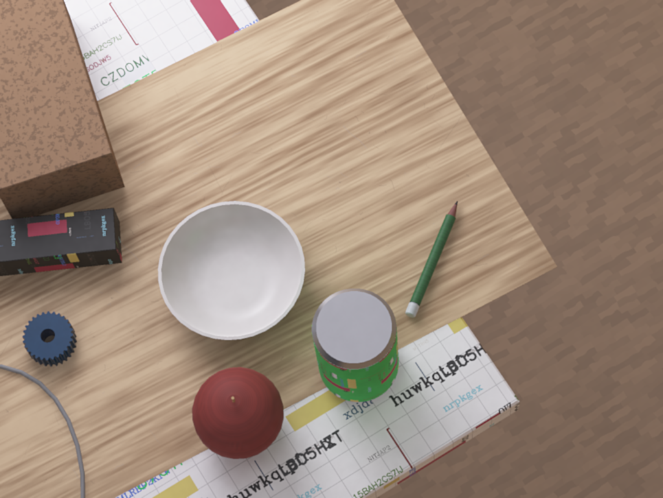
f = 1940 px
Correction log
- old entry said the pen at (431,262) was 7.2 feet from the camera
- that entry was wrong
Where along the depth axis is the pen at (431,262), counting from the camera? approx. 5.9 feet
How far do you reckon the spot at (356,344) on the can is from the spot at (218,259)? approx. 0.7 feet
